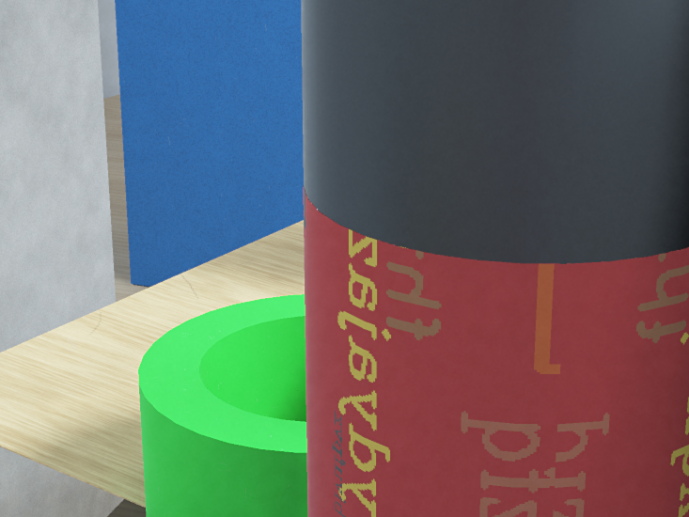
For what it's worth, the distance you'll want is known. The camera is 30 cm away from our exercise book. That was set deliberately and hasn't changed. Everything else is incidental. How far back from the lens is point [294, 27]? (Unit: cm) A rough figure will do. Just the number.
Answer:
249
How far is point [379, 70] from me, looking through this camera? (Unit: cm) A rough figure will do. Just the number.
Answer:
28
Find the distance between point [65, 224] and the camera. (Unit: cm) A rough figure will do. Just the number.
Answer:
108
